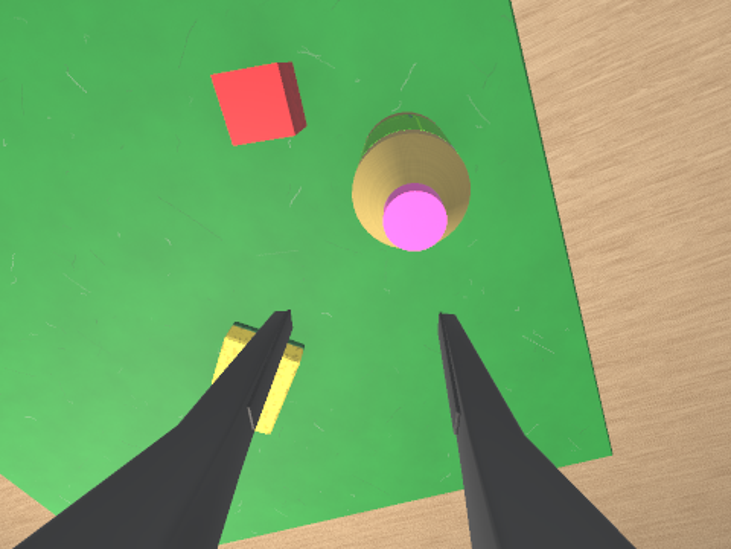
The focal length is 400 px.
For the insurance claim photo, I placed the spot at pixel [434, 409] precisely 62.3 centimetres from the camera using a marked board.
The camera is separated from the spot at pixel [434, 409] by 62.3 centimetres.
